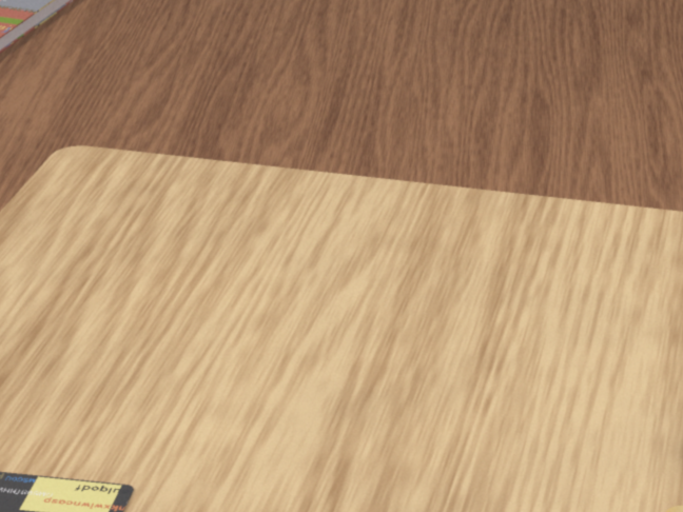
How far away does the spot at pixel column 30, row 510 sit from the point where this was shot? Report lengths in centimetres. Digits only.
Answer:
78.9
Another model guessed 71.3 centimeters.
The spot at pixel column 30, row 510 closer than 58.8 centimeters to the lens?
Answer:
Nope.
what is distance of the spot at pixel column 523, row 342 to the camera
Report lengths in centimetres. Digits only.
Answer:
91.6
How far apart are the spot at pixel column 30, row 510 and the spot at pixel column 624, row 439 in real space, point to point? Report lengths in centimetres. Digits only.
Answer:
24
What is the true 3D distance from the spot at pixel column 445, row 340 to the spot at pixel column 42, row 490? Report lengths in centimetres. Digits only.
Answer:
20.4
